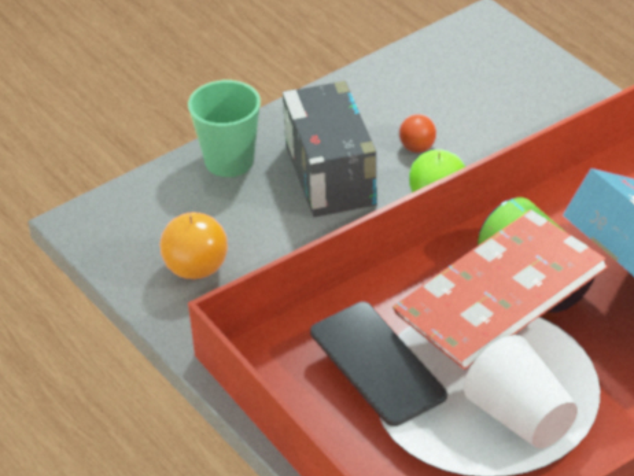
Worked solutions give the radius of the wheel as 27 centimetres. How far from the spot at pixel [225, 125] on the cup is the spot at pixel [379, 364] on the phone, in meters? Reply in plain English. Straight-line distance, the spot at pixel [379, 364] on the phone to the spot at pixel [225, 125] on the cup: 0.35 m.
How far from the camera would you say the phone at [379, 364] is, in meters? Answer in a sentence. The distance between the lens and the phone at [379, 364] is 1.64 m.
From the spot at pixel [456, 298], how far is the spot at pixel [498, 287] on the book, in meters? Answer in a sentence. The distance from the spot at pixel [498, 287] on the book to the spot at pixel [456, 298] is 0.04 m.
